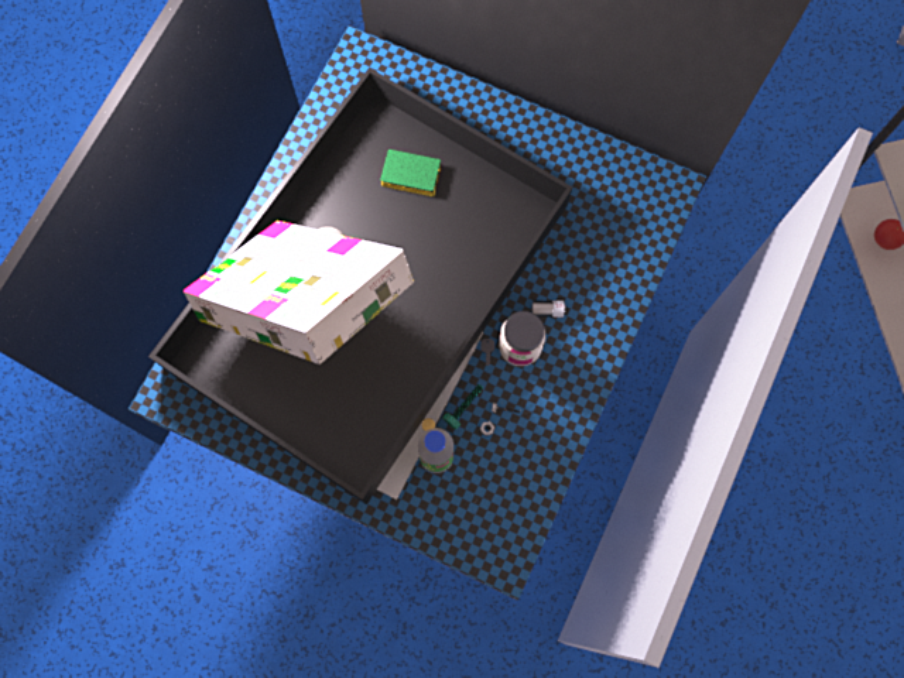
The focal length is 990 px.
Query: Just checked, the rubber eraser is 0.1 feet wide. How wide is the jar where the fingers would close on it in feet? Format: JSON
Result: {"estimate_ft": 0.2}
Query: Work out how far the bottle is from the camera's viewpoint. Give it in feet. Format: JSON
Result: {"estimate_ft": 4.7}
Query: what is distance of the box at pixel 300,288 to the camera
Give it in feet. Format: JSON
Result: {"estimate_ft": 4.6}
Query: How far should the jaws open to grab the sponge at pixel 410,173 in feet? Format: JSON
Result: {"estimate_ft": 0.3}
